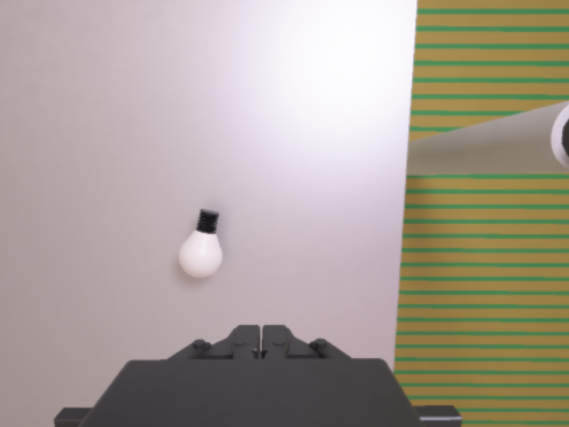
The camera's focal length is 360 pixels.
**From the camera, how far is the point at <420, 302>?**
1.122 m

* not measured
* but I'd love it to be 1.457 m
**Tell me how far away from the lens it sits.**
1.122 m

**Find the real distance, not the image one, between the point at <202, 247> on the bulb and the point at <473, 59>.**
1.009 m

